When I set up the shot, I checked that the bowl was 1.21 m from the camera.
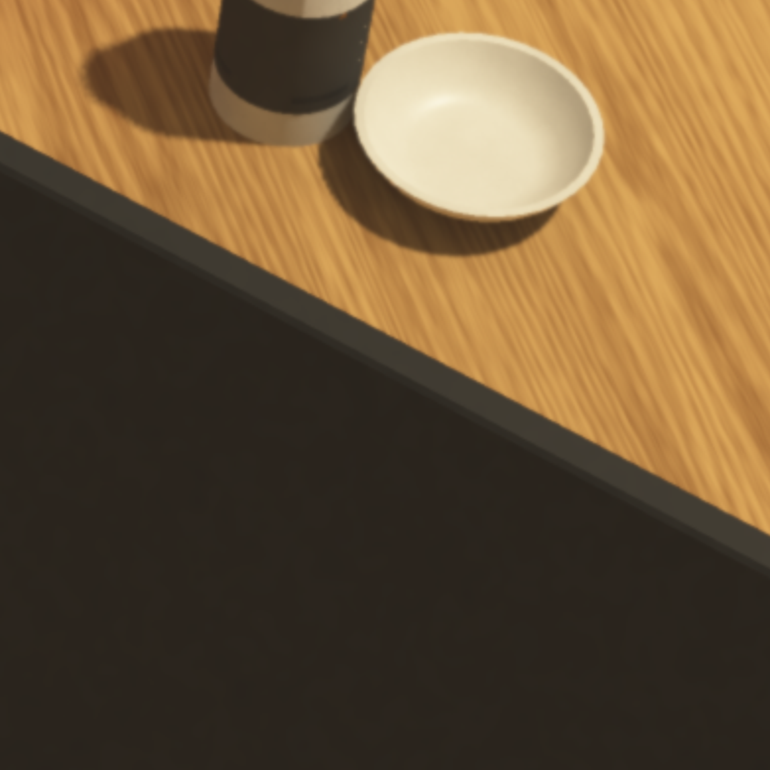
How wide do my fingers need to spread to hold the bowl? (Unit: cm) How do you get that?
Distance = 121.0 cm (your figure)
Edges: (355, 106), (601, 148)
Span in pixels = sqrt((601 - 355)**2 + (148 - 106)**2) = 250 px
Focal length ~ 4220 px
Real span = distance * span in pixels / focal length = 121.0 * 250 / 4220 = 7.2 cm
